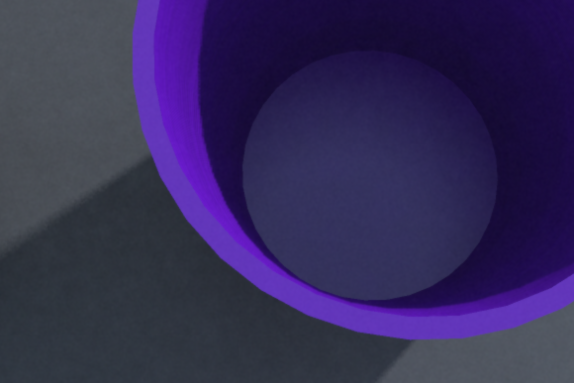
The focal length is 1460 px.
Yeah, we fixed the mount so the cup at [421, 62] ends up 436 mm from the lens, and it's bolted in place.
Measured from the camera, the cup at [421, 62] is 436 mm away.
